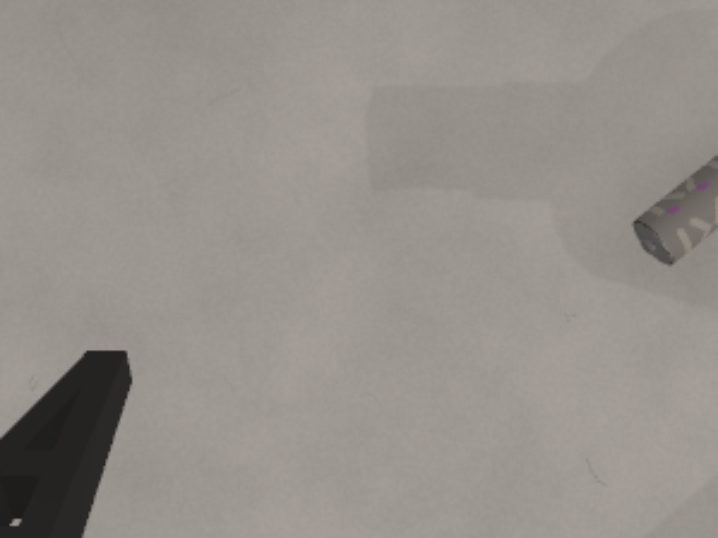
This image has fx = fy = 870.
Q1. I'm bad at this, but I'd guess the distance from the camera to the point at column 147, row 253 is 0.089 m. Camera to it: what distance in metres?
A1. 0.168

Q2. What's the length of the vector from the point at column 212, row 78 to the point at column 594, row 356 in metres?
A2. 0.091

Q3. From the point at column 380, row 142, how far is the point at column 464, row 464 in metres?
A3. 0.062

